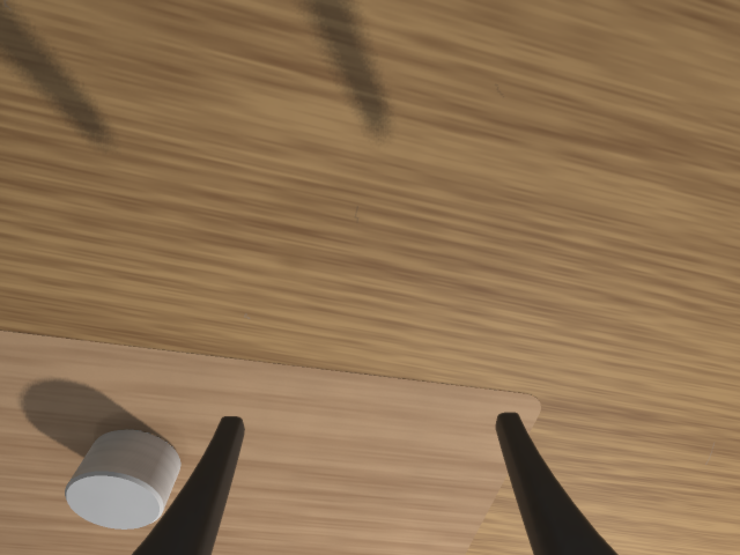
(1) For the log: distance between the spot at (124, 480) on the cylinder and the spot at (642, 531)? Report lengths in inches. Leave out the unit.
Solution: 10.1
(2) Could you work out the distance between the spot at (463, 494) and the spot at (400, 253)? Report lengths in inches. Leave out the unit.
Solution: 5.4
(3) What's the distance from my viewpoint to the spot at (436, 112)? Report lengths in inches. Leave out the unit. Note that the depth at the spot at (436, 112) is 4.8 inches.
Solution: 4.8
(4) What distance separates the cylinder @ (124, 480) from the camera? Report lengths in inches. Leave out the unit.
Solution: 6.5
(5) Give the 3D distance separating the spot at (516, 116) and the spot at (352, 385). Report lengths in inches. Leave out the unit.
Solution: 4.5
